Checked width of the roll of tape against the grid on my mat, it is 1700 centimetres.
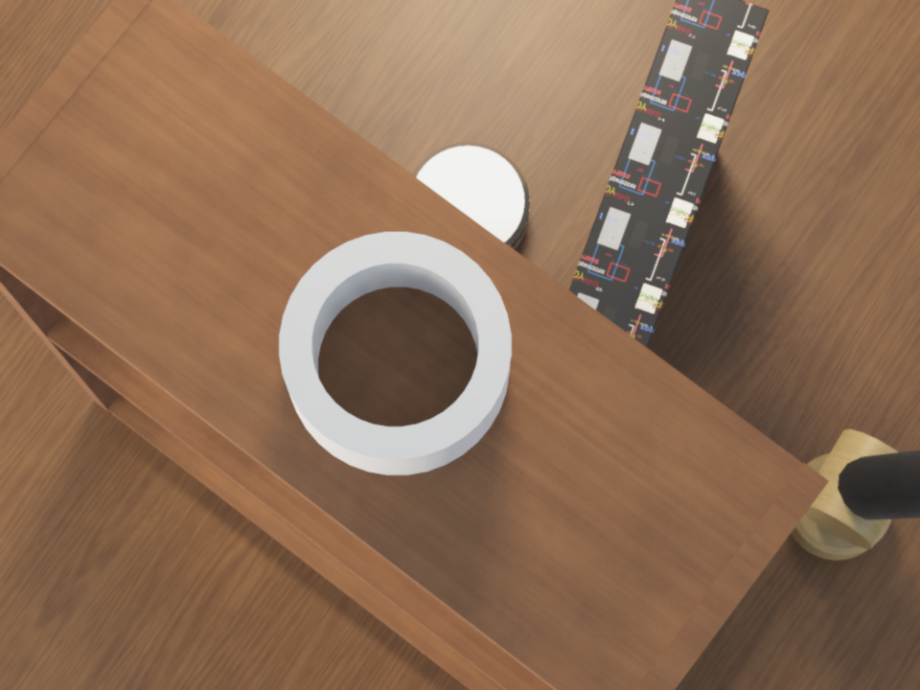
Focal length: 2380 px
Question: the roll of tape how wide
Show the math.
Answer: 1700 centimetres can't be right, so I'll go by the picture.
Distance ≈ 107.7 cm
Endpoints: (279, 353), (510, 353)
Apparent span = 510 - 279 = 231 px
True span = distance · apparent span / focal length = 107.7 · 231 / 2380 = 10.5 cm
